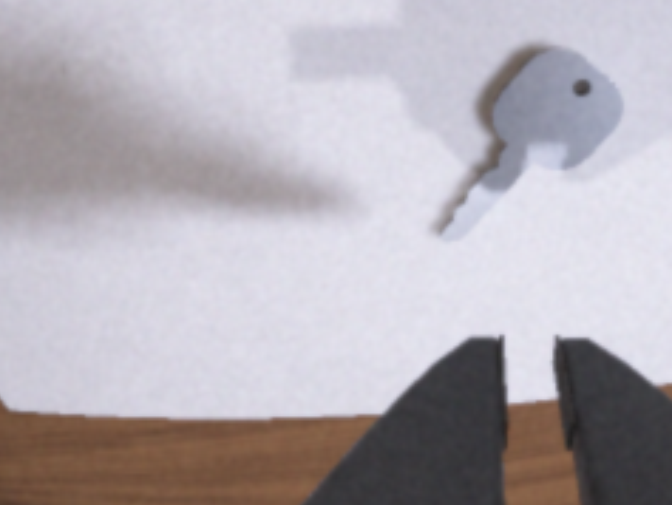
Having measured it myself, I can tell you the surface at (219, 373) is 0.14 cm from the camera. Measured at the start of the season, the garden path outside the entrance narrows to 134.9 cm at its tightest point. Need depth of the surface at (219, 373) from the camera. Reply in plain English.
It looks closer to 18.9 cm, so I'd double-check that 0.14 cm.
